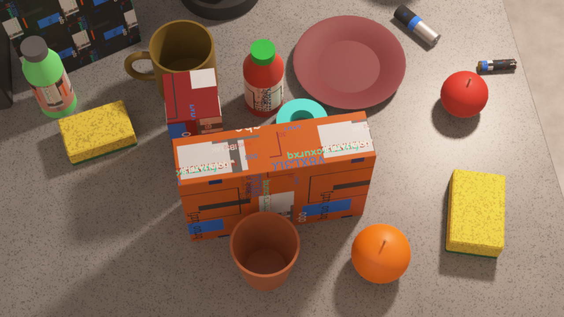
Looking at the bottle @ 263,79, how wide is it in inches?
Probably around 1.9 inches.
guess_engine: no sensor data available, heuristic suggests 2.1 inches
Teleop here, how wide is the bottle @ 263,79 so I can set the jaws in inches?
It measures about 1.9 inches.
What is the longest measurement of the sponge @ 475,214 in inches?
Estimated 4 inches.
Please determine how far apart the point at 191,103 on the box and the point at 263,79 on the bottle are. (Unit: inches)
About 4.2 inches apart.
